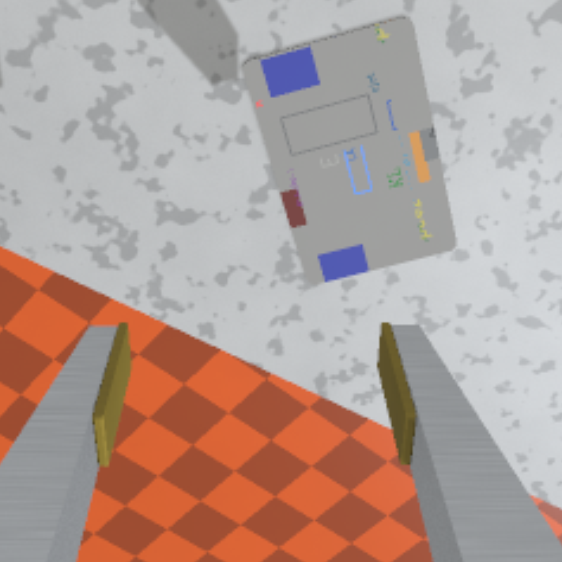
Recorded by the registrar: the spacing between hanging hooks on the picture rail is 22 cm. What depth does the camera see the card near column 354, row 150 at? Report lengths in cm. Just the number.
21.8
